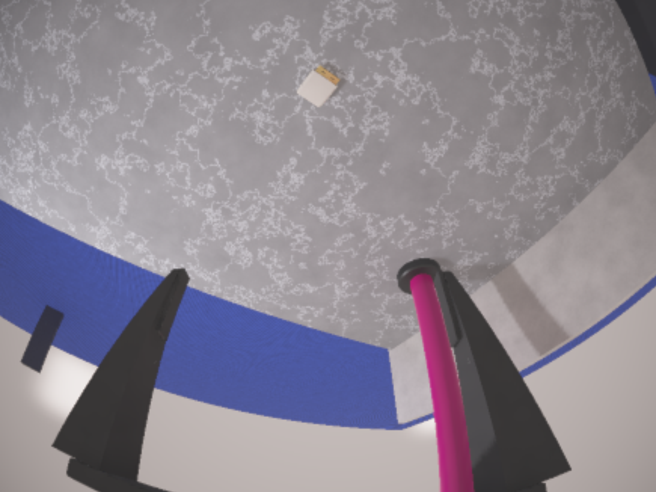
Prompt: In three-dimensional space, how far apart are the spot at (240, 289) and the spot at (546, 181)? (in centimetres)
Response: about 61.6 cm

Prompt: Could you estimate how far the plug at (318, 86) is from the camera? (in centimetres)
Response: about 32.5 cm

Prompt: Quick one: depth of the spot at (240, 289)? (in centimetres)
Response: about 59.6 cm

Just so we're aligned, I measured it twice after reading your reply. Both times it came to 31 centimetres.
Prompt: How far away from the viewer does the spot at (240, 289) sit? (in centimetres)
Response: 31 cm

